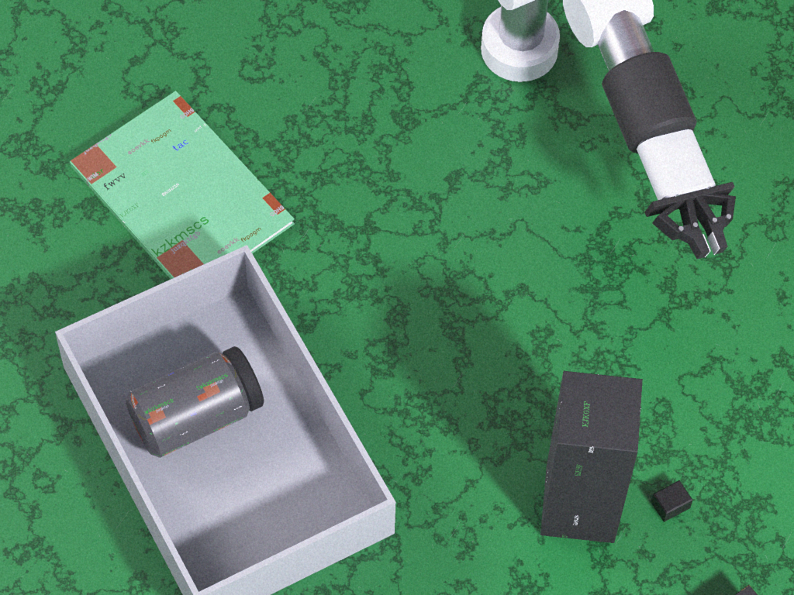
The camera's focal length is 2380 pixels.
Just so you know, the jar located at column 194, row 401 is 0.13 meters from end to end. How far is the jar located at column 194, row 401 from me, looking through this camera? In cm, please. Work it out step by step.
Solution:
True size ≈ 13.0 cm (given)
Endpoints: (135, 428), (253, 373)
Apparent size = √((253 − 135)² + (428 − 373)²) = 130 px
Distance = focal length × true size / apparent size = 2380 × 13.0 / 130 = 238.0 cm
